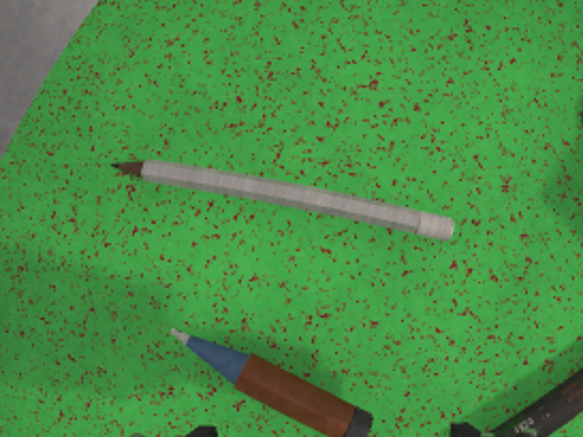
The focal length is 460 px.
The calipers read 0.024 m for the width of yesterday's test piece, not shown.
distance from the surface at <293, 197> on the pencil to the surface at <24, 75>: 1.183 m
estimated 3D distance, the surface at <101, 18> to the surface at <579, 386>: 0.281 m
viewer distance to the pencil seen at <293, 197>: 0.179 m
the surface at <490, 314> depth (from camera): 0.176 m
